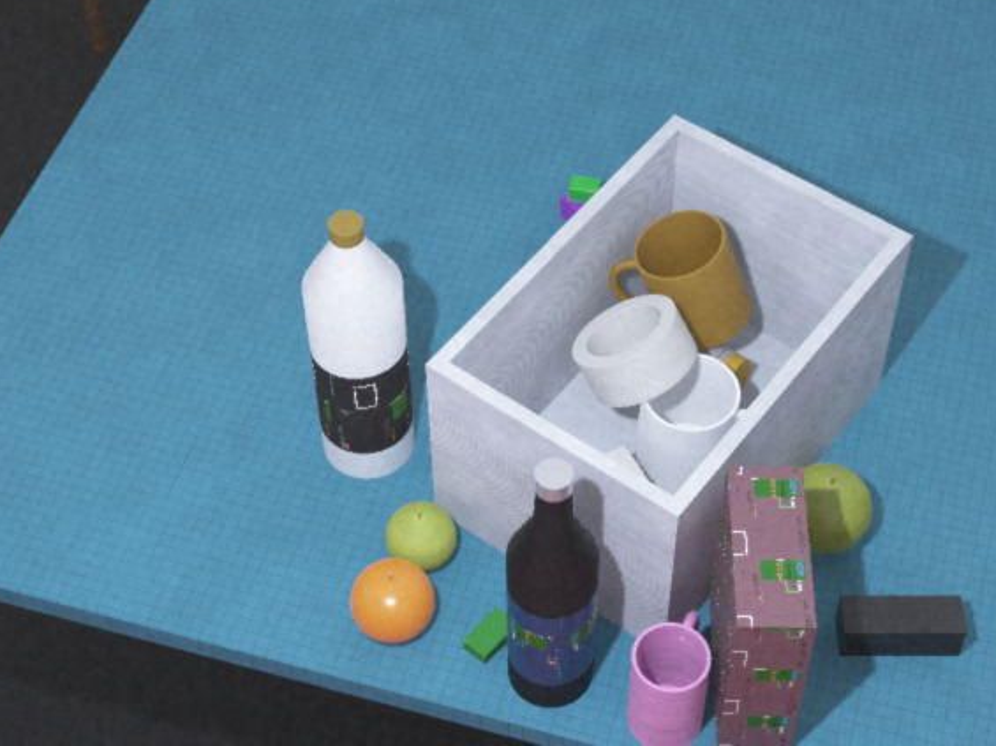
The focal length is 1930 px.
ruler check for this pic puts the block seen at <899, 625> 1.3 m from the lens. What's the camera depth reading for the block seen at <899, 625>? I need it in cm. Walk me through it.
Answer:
Distance from the camera = 130.0 cm (from the question)
Answer: 130.0 cm
